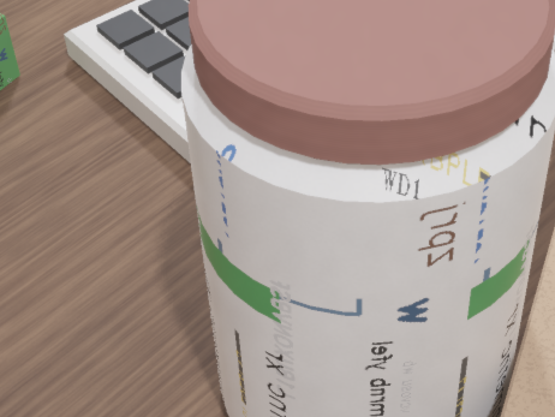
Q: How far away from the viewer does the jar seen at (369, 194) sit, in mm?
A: 220
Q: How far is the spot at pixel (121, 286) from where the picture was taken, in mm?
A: 361
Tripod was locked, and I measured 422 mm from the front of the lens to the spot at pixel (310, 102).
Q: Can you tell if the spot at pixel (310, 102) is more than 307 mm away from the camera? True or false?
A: True.
